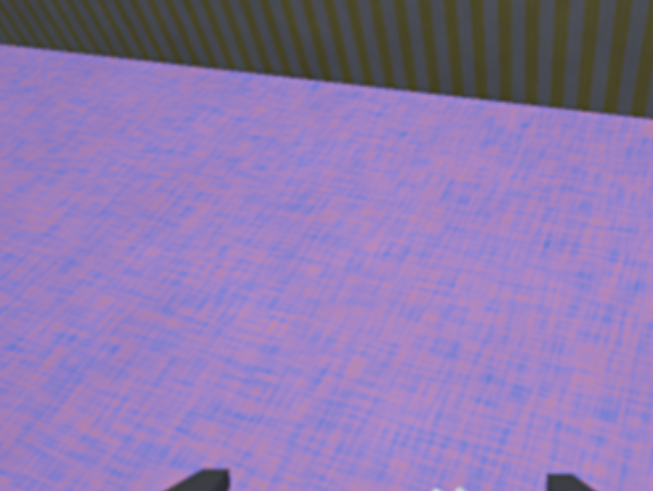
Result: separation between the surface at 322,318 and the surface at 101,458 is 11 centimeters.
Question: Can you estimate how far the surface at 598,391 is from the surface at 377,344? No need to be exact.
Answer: 10 centimeters

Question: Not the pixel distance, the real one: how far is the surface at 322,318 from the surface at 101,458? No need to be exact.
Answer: 11 centimeters

